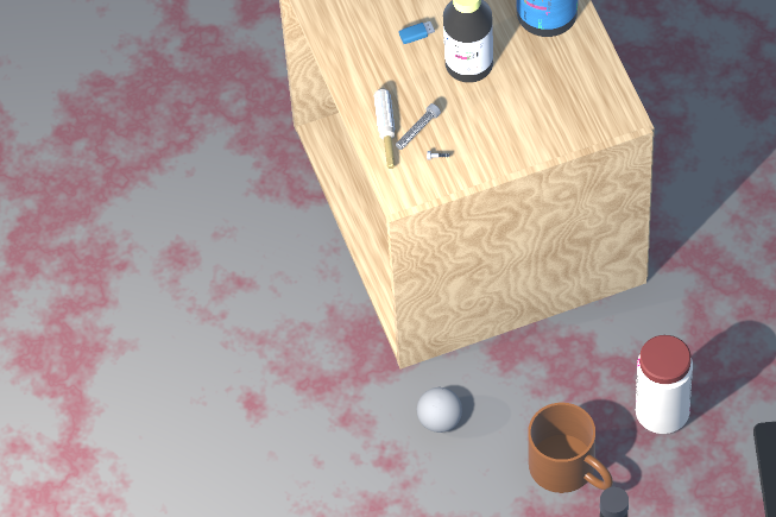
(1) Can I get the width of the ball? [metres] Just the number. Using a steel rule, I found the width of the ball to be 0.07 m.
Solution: 0.07
